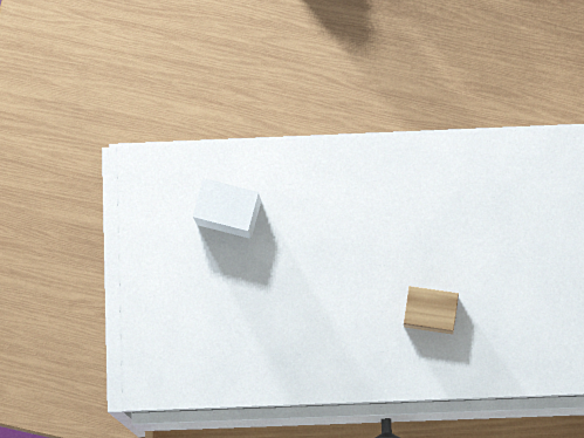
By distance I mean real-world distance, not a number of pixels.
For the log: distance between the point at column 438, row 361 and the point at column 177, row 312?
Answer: 0.25 meters
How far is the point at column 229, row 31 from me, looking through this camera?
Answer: 3 meters
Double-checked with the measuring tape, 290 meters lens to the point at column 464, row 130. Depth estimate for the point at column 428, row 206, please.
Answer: 2.66 meters
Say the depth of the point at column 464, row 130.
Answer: Roughly 2.67 meters. The 290 meters figure must have the wrong number or unit.
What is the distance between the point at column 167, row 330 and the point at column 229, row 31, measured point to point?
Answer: 0.47 meters
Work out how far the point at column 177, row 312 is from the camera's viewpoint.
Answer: 2.66 meters
